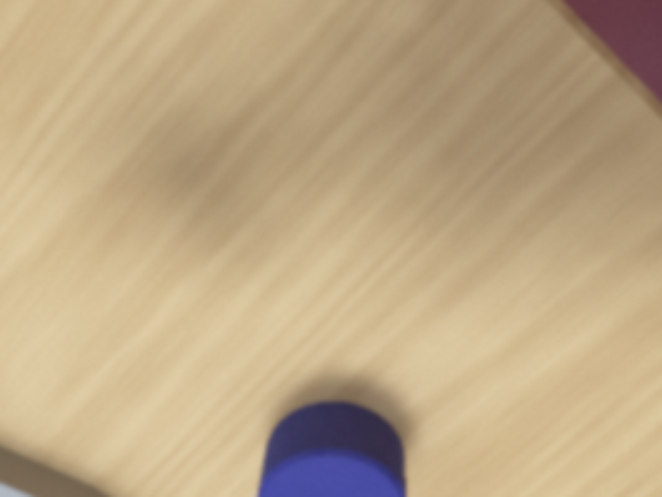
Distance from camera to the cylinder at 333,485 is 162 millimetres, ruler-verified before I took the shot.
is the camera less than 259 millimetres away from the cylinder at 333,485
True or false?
True
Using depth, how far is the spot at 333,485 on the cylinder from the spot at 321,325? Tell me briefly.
Straight line: 29 millimetres.
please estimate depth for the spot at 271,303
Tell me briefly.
166 millimetres.
